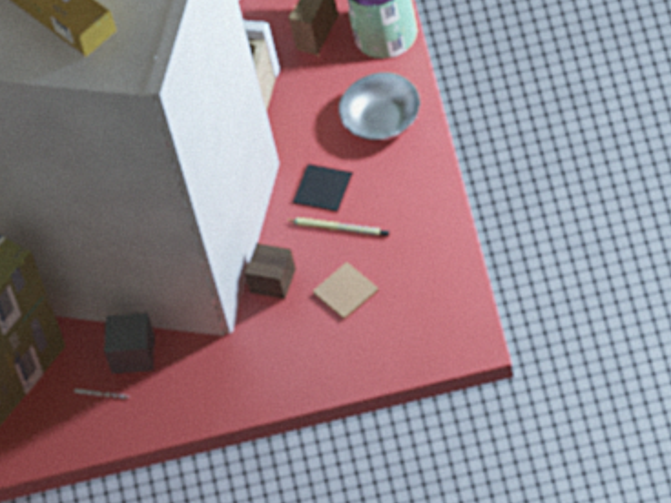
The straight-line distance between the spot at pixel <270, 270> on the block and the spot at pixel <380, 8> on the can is 0.35m.
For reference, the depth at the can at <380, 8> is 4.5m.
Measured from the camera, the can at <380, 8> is 4.5m away.
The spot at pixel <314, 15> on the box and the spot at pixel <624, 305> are 0.87m apart.
